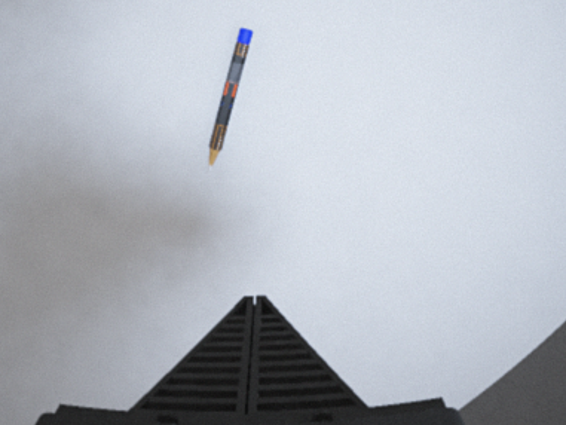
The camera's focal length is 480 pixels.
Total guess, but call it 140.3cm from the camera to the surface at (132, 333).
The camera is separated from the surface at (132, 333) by 40.5cm.
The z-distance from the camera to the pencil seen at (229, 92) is 32.7cm.
